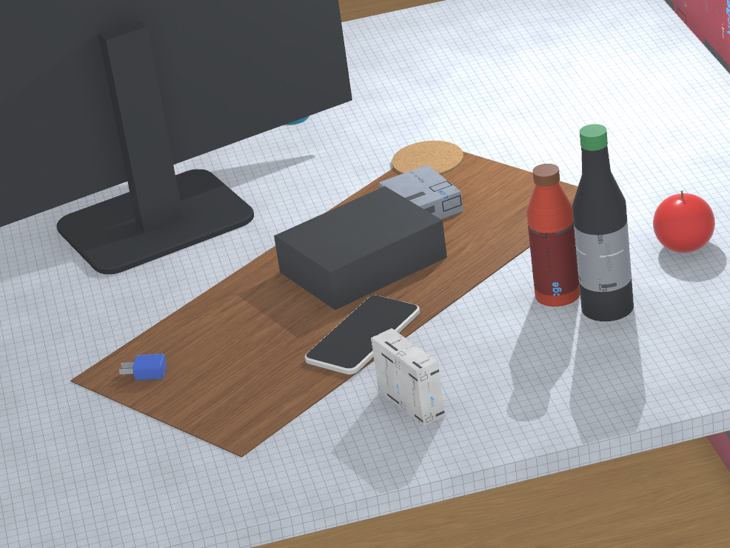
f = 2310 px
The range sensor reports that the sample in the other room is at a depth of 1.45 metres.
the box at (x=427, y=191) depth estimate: 2.88 metres
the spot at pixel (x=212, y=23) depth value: 2.88 metres
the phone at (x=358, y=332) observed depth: 2.66 metres
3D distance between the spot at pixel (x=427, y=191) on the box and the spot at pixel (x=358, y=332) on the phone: 0.29 metres
